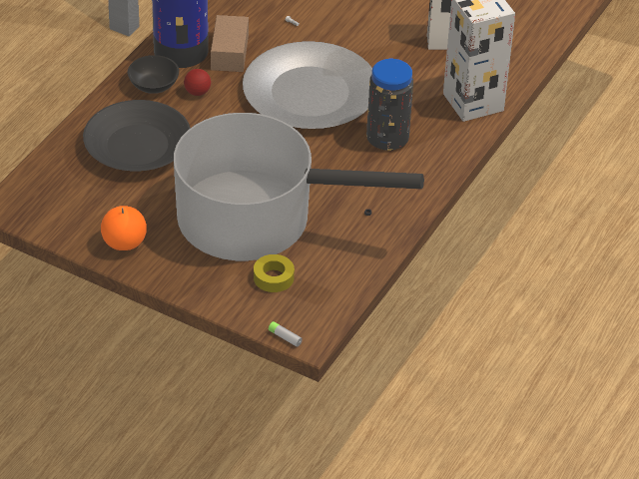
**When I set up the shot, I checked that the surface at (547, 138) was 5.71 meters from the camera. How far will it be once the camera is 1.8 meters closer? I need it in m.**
3.91 meters

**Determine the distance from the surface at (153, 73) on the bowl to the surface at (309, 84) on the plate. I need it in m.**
0.32 meters

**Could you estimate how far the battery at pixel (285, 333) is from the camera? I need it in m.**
3.75 meters

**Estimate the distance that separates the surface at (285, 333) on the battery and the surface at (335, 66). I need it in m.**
0.77 meters

